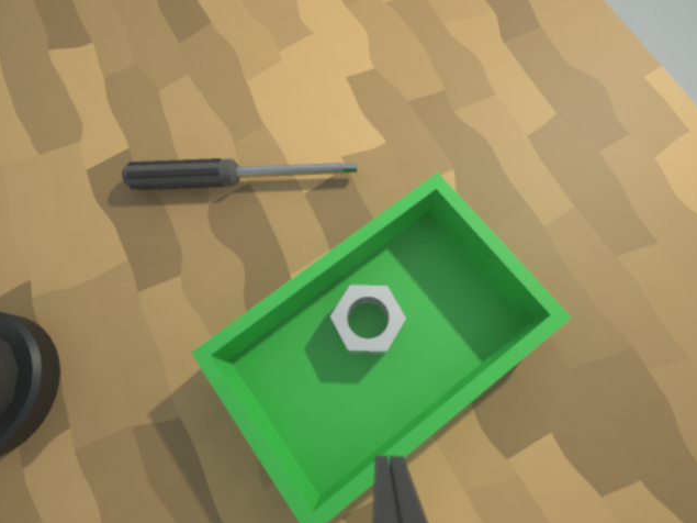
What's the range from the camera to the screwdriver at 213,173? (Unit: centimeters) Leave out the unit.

29.5

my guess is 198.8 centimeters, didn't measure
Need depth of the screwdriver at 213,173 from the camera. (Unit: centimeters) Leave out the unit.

29.5

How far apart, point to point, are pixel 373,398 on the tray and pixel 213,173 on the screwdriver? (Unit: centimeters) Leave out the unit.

17.8

